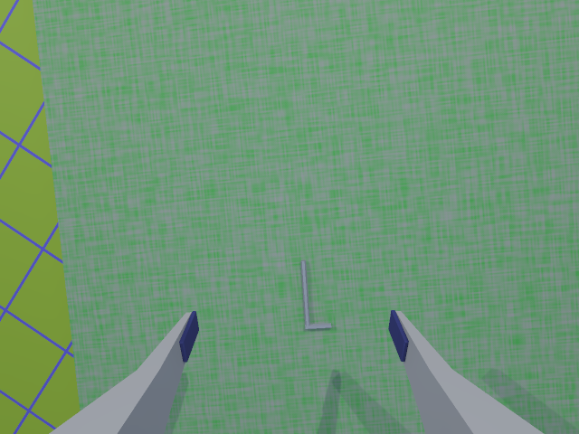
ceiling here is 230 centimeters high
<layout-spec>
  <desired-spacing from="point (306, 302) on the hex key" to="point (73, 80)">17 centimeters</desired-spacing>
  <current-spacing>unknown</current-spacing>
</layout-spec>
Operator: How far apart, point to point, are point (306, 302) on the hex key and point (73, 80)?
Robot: That's roughly 19.2 centimeters.
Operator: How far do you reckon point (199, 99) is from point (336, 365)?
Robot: I get 17.7 centimeters.
